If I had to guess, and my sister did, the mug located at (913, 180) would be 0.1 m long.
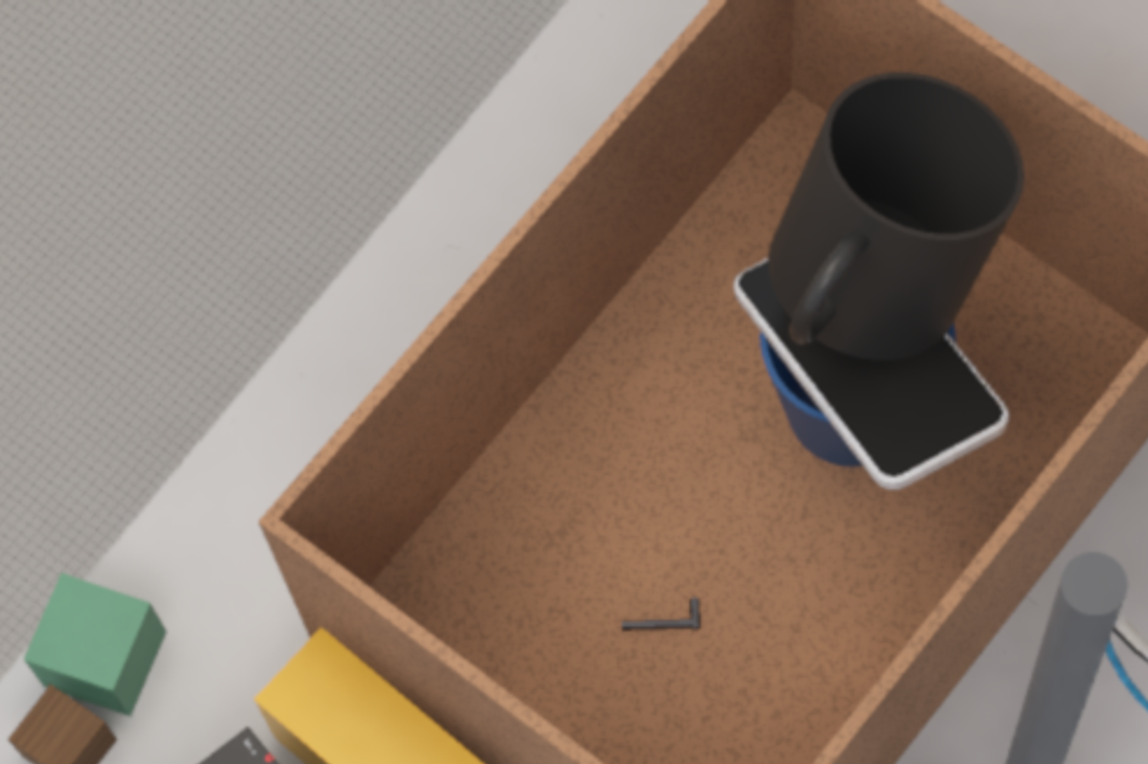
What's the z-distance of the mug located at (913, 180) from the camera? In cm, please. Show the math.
True size ≈ 12.6 cm
Endpoints: (839, 348), (954, 85)
Size in the image = √((954 − 839)² + (348 − 85)²) = 287 px
Focal length ≈ 3130 px
Distance from the camera = focal length × true size ÷ size in the image = 3130 × 12.6 ÷ 287 = 137.4 cm
